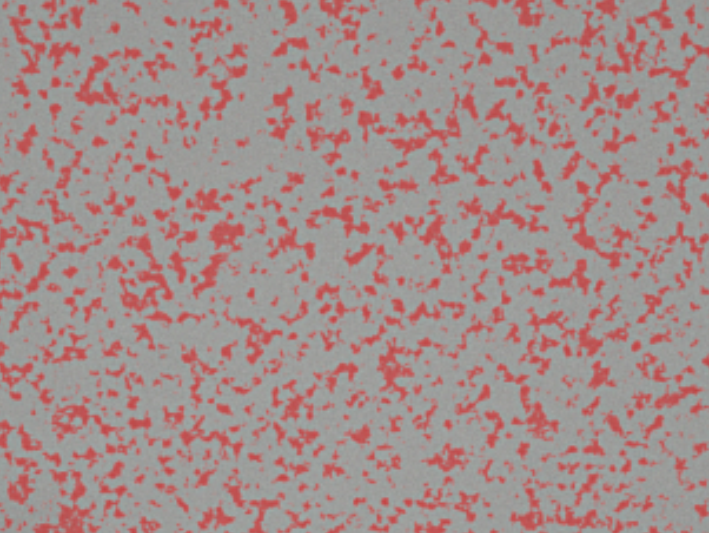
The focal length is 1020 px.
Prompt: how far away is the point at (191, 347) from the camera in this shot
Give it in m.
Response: about 0.158 metres

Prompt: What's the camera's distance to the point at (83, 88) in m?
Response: about 0.15 metres

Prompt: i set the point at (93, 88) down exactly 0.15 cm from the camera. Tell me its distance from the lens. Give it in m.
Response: Roughly 0.15 metres. The 0.15 cm figure must have the wrong number or unit.

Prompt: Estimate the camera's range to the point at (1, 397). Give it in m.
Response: about 0.157 metres

